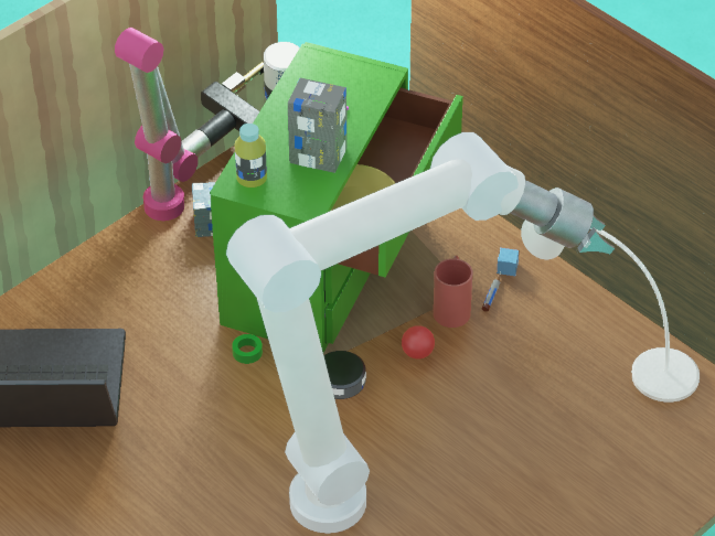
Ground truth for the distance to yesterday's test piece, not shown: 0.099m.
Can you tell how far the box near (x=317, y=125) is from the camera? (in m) 3.45m
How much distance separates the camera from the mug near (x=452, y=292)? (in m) 3.64m
